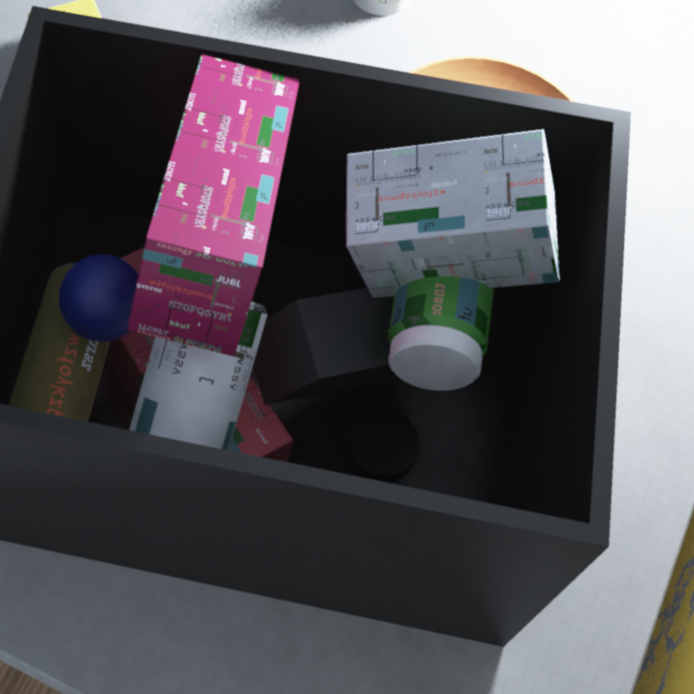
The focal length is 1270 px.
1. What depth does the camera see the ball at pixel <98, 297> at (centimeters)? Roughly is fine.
~80 centimetres
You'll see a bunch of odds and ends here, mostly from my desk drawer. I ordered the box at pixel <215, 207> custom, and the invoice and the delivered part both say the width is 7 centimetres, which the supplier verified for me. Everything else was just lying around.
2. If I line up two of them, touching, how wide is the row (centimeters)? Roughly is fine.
14 centimetres
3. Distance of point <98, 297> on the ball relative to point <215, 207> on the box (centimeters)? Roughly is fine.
~11 centimetres
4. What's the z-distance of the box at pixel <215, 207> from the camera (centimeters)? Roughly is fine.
~78 centimetres
